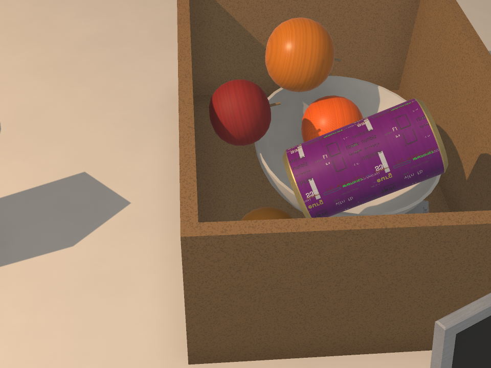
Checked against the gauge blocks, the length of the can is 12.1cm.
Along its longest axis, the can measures 12.1cm.
